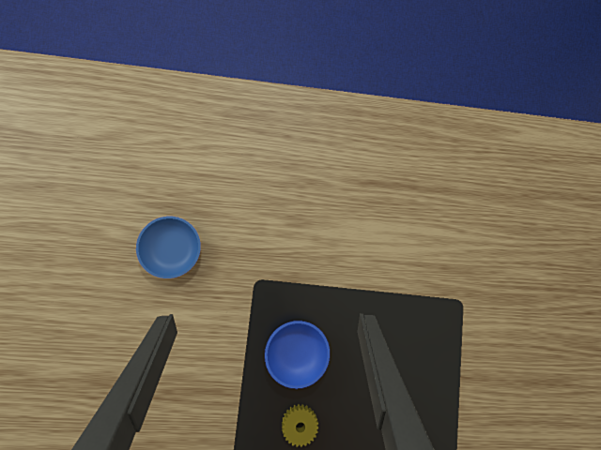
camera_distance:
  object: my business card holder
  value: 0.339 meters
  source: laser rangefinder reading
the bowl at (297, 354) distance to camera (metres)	0.431
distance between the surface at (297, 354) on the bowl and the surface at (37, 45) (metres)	1.415
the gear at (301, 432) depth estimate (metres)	0.413
